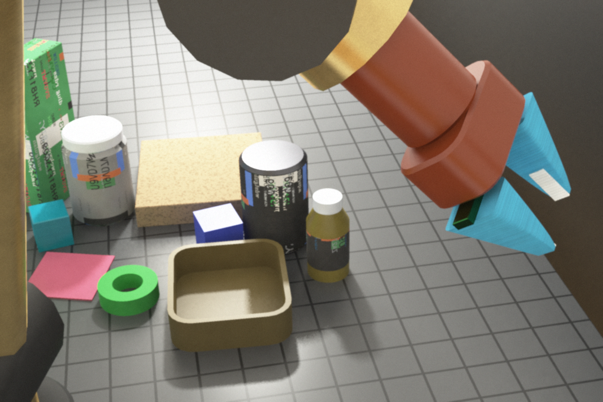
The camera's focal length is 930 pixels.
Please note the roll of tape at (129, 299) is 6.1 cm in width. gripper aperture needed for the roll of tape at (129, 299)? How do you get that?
Real size: about 6.1 cm (from the question)
Answer: 6.1 cm
